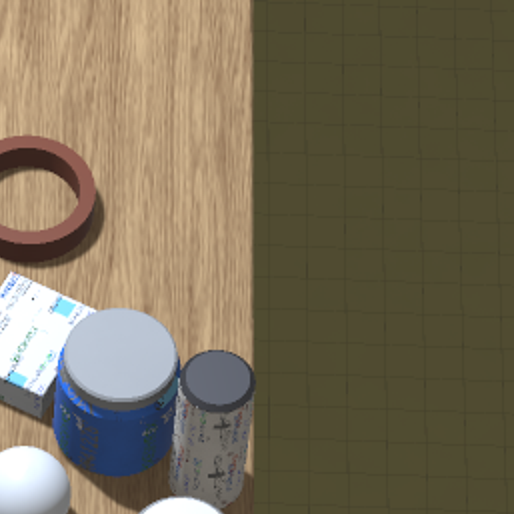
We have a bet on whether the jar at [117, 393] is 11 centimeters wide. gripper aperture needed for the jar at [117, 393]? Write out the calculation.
Distance: about 408.8 cm
Endpoints: (57, 384), (176, 399)
Size in pixels = sqrt((176 - 57)^2 + (399 - 384)^2) = 120 px
Focal length: about 5800 px
Actual size = distance * size in pixels / focal length = 408.8 * 120 / 5800 = 8.5 cm
